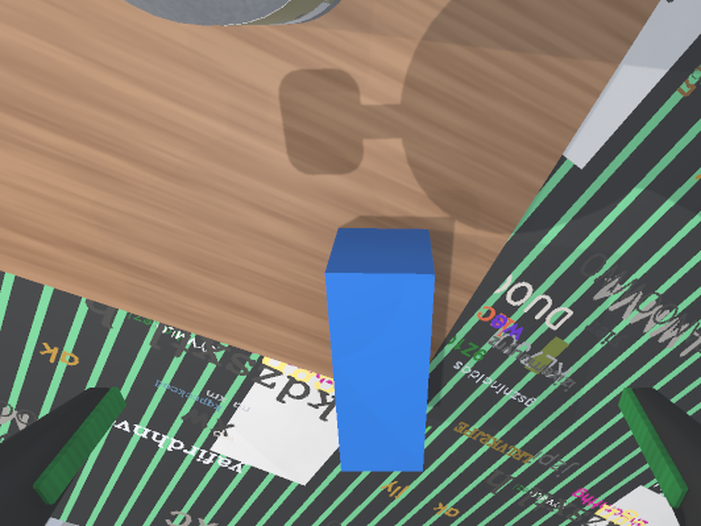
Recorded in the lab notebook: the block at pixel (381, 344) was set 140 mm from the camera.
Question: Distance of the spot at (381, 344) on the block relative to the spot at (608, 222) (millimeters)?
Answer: I get 91 mm.

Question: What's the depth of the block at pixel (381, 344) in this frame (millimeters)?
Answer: That's given as 140 mm.

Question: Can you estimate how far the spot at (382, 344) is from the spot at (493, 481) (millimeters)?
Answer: Straight line: 134 mm.

